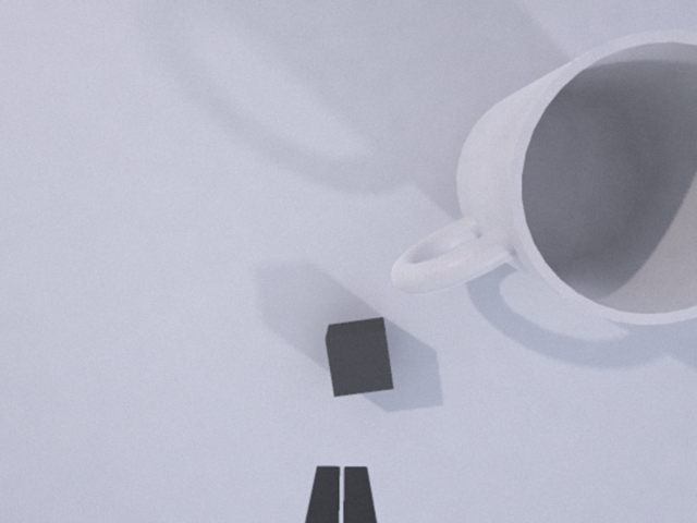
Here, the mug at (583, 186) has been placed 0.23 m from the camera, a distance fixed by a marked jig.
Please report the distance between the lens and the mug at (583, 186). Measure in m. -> 0.23 m
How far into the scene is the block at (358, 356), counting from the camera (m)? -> approximately 0.222 m
